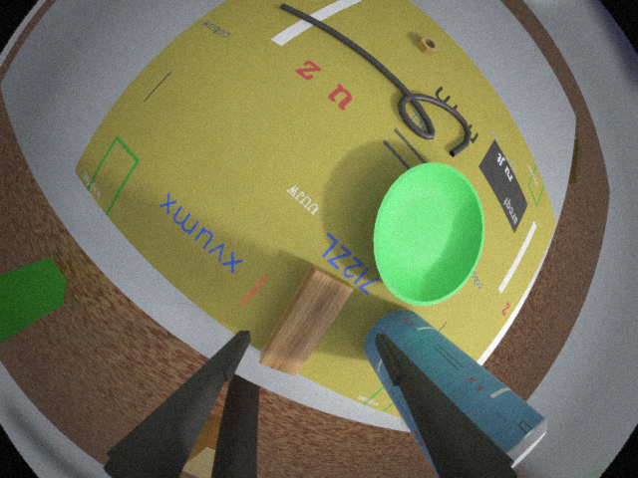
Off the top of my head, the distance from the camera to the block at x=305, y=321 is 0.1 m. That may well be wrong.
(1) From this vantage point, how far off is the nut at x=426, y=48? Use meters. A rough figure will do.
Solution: 0.13 m
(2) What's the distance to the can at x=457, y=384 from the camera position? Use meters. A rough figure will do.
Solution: 0.08 m
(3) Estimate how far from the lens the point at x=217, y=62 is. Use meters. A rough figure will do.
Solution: 0.11 m
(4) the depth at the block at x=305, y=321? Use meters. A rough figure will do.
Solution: 0.13 m
